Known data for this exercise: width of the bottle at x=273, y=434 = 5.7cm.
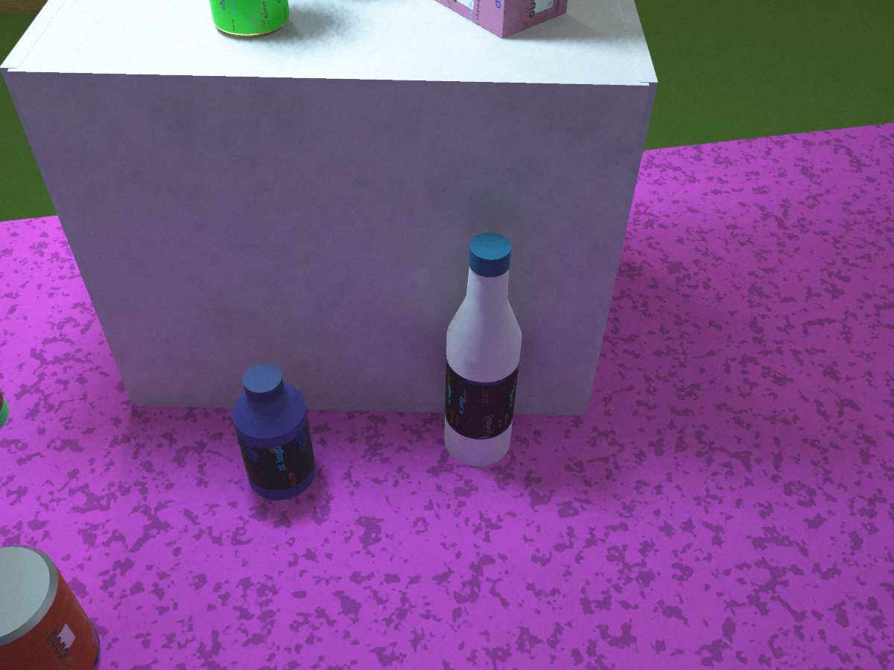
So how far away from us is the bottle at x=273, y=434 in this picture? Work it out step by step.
True span = 5.7 cm, as given
Edges: (237, 440), (307, 422)
Span in pixels = sqrt((307 - 237)^2 + (440 - 422)^2) = 72 px
Focal length ≈ 870 px
Depth = focal length * true span / span in pixels = 870 * 5.7 / 72 = 68.9 cm
